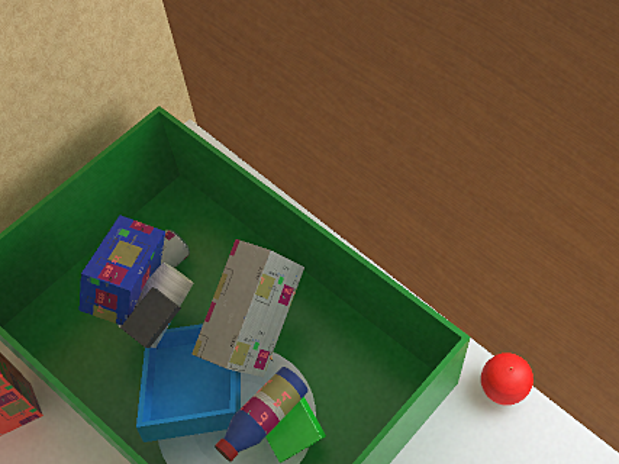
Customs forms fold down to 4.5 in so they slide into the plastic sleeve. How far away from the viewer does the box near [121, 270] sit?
44 in.
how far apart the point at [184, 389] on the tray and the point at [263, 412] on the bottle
6.5 in.
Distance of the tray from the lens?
46.9 in.
